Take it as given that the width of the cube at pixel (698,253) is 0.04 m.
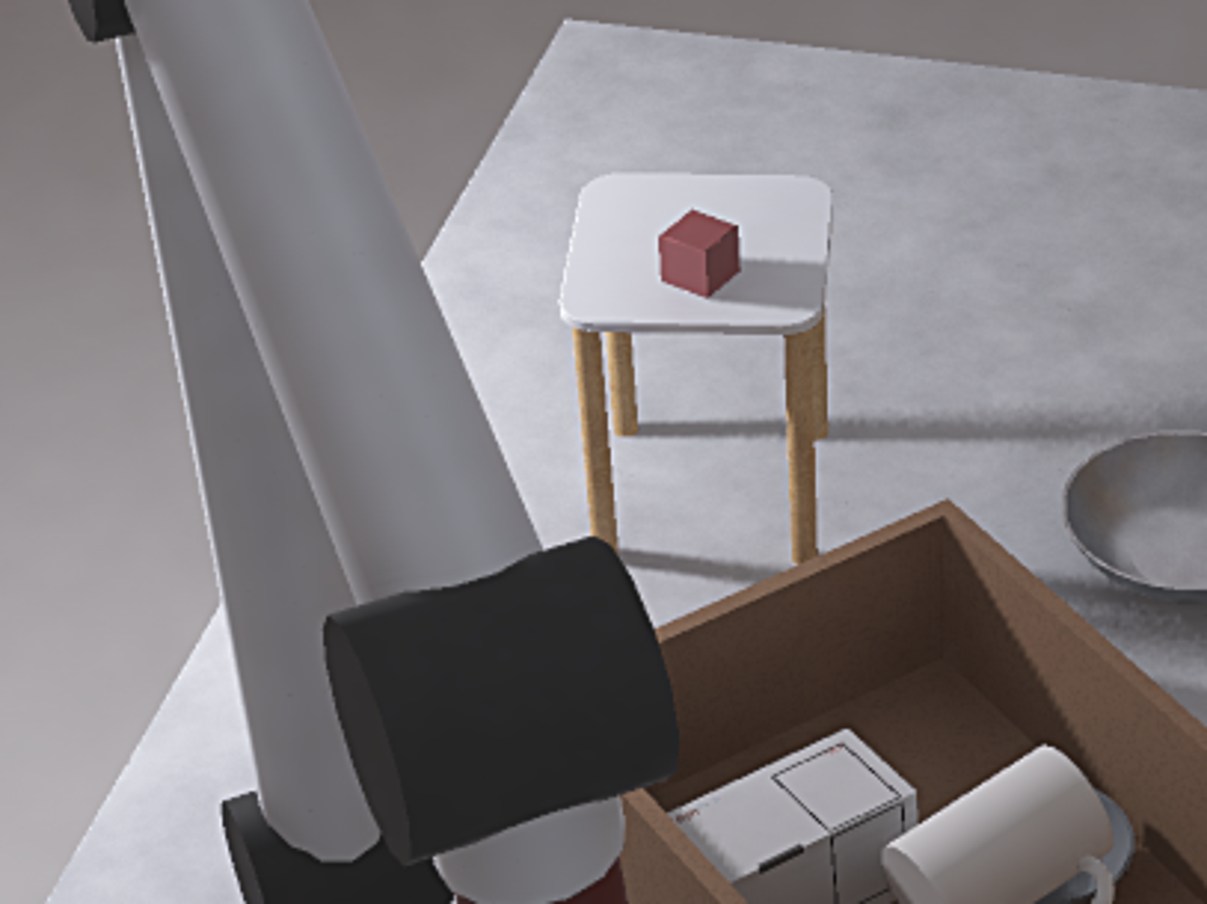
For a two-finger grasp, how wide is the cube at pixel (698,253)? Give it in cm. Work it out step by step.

Real size = 4.0 cm (your figure)
Answer: 4.0 cm
